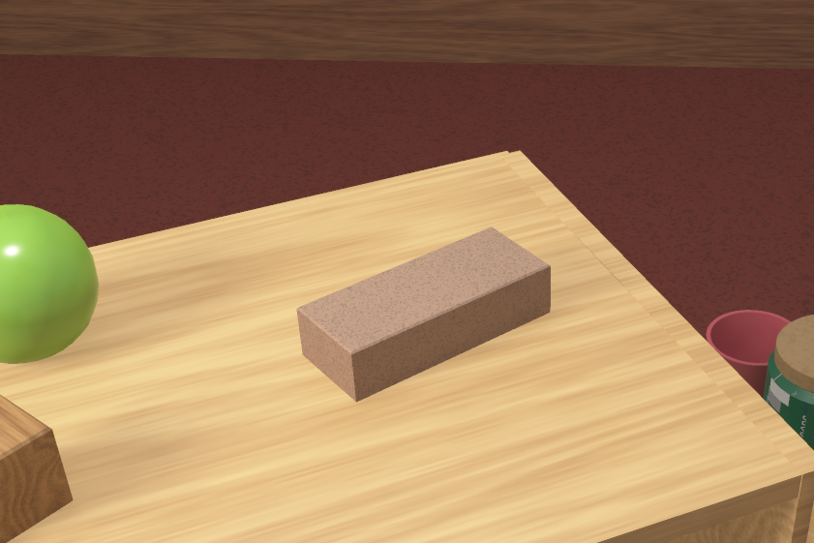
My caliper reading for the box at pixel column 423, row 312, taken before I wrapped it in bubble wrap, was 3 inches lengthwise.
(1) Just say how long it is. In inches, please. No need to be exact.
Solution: 3 inches.
